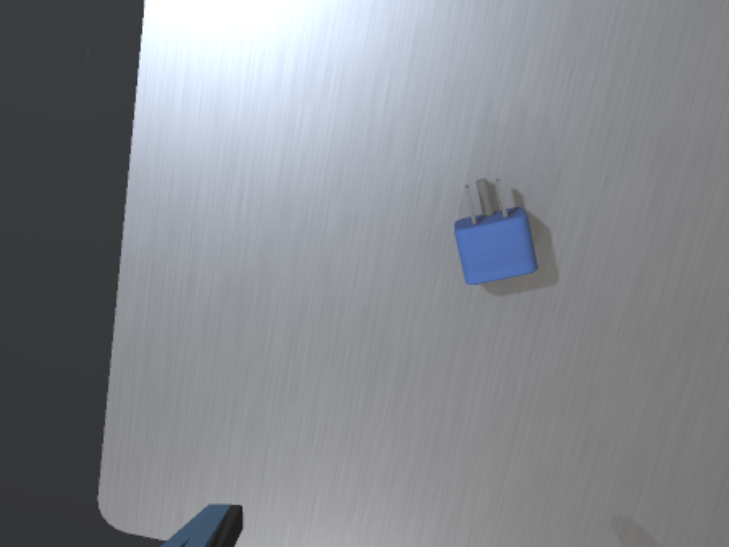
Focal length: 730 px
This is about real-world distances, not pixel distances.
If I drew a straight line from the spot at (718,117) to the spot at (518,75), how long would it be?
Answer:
8.4 centimetres
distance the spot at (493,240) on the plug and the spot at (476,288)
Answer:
3.8 centimetres
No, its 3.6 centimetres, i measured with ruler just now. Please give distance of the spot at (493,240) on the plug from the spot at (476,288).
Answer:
3.6 centimetres
